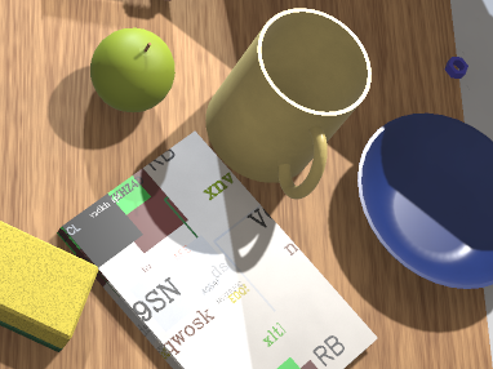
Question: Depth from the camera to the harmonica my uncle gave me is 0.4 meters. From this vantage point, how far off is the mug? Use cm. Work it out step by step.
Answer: Physical size ~ 13.8 cm
Edge pixels: (246, 175), (332, 17)
Size in pixels = sqrt((332 - 246)**2 + (175 - 17)**2) = 180 px
Focal length ~ 1910 px
Distance from the camera = focal length * physical size / size in pixels = 1910 * 13.8 / 180 = 146.4 cm
